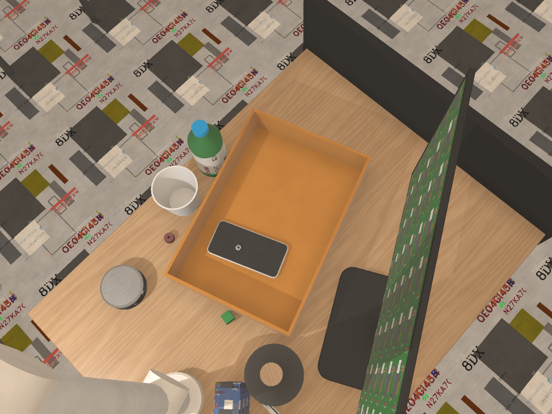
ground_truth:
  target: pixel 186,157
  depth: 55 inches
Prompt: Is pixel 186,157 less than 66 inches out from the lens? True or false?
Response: True.

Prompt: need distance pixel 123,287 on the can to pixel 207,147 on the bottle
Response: I get 9 inches.

